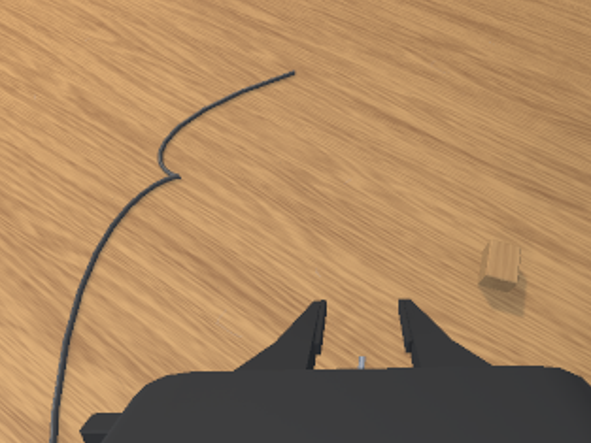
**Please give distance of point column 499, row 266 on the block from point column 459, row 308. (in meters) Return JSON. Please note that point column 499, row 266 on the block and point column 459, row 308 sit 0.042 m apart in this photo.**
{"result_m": 0.042}

